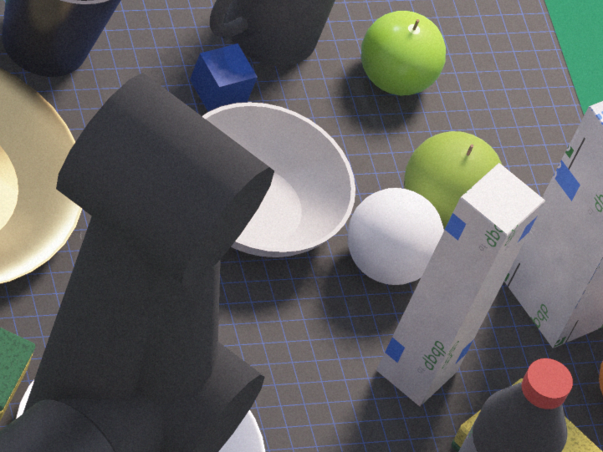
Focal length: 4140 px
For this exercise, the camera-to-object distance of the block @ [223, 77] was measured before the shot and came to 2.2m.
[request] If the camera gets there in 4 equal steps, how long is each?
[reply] 0.55m
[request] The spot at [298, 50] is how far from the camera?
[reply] around 2.24m
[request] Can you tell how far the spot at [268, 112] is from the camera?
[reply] around 2.19m
